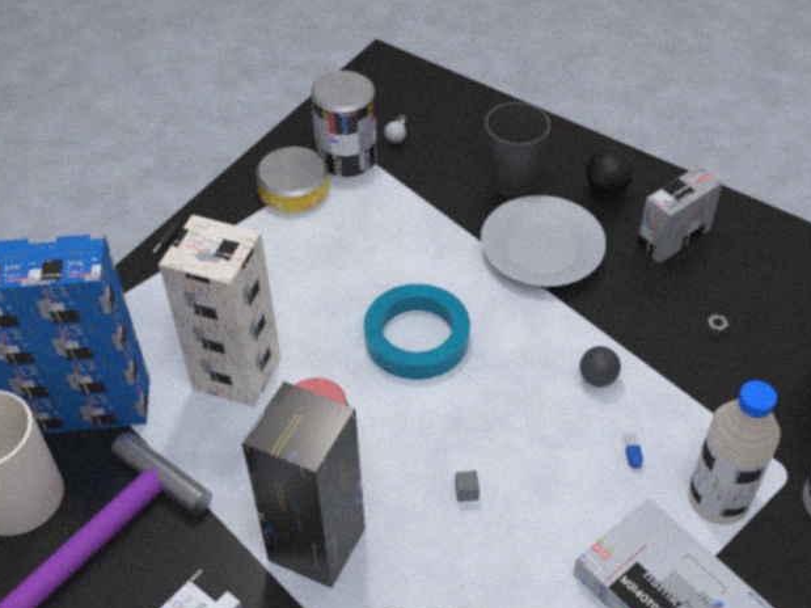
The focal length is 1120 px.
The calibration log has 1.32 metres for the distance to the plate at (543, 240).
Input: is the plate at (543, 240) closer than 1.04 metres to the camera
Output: No.
